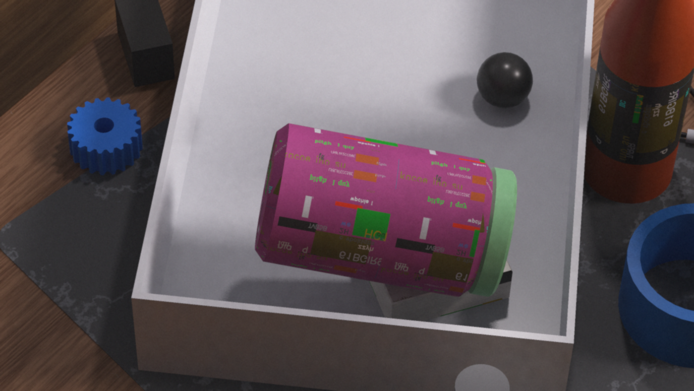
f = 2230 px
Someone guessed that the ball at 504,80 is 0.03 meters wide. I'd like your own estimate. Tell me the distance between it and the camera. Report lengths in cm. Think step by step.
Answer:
True size: about 3.7 cm
Endpoints: (477, 80), (532, 80)
Apparent size = 532 - 477 = 55 px
Depth = focal length * true size / apparent size = 2230 * 3.7 / 55 = 150.0 cm
